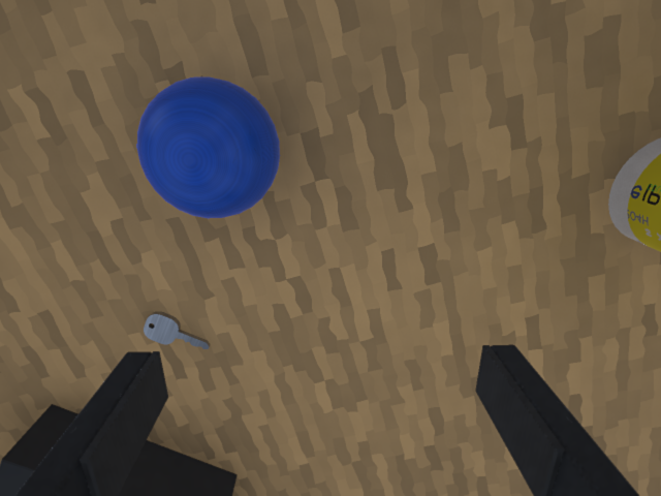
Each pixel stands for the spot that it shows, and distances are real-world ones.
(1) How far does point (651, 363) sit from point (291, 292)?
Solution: 10.2 inches
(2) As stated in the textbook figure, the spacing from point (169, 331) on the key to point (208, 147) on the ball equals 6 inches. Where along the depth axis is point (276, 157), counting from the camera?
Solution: 7 inches
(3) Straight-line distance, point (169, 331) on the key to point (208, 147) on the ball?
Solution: 6 inches
